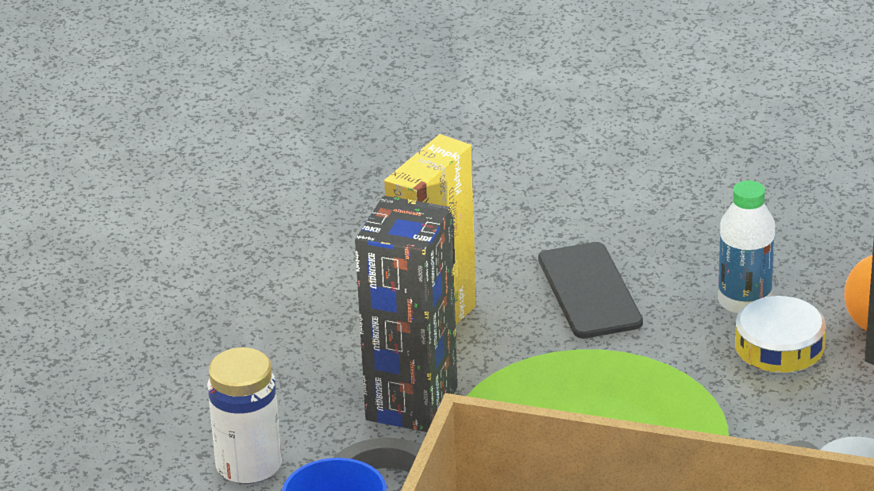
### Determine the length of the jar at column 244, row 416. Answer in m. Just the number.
0.13

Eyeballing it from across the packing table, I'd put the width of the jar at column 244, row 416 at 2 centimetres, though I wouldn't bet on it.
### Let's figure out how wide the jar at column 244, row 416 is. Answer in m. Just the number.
0.06

